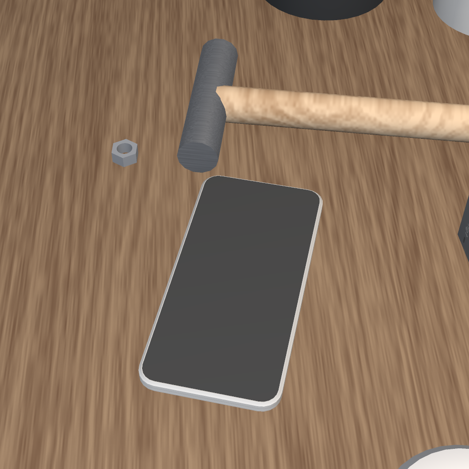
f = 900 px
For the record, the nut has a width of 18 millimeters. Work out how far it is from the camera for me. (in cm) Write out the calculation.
Real size ≈ 1.8 cm (given)
Opposite edges: (111, 152), (138, 152)
Size in pixels = 138 - 111 = 27 px
Depth = focal length × real size / size in pixels = 900 × 1.8 / 27 = 60.0 cm
